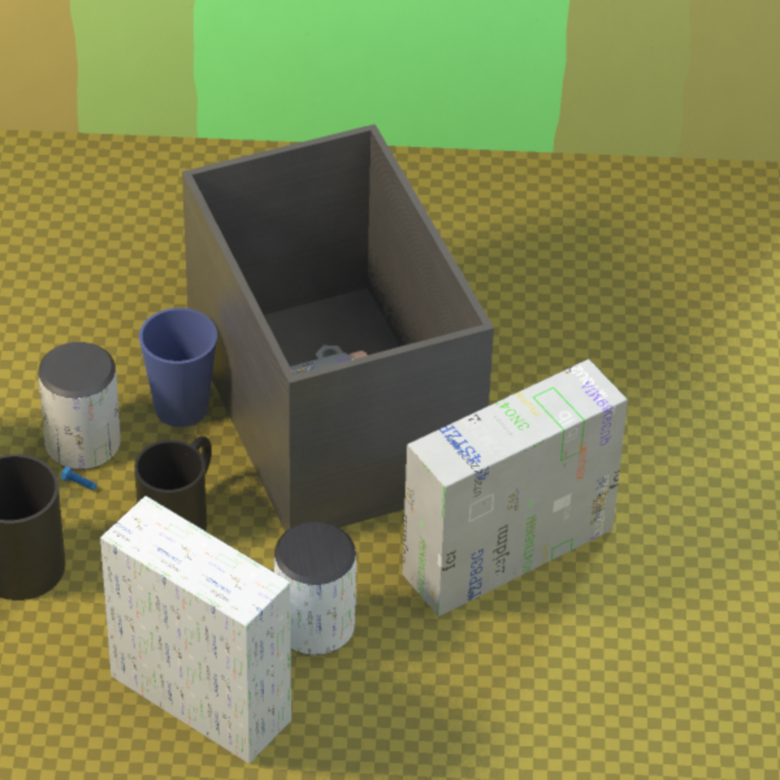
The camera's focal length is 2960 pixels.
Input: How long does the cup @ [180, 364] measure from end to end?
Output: 0.12 metres
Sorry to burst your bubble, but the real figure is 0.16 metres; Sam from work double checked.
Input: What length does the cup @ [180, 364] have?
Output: 0.16 metres
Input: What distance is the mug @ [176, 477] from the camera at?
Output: 3.86 metres
